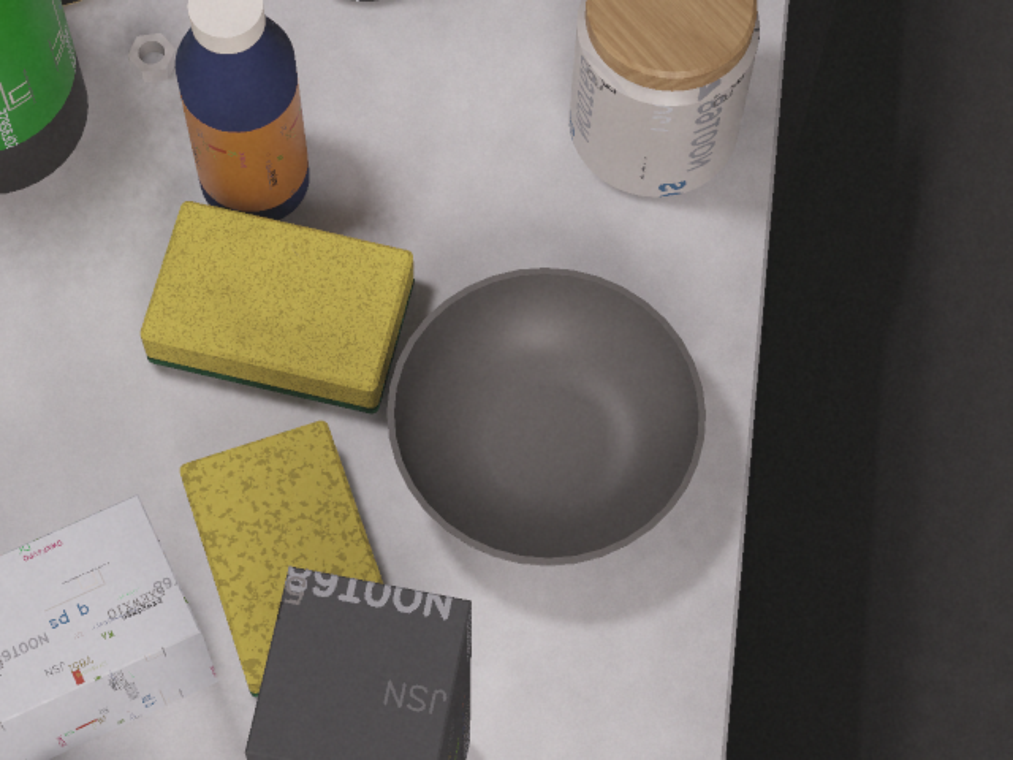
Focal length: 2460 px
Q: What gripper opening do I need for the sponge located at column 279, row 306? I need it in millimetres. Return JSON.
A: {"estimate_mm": 72}
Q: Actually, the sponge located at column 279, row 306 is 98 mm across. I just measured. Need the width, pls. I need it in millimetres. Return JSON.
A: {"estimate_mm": 98}
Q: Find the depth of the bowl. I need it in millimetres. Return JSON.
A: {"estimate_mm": 1459}
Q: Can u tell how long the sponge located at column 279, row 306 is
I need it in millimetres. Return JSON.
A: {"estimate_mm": 146}
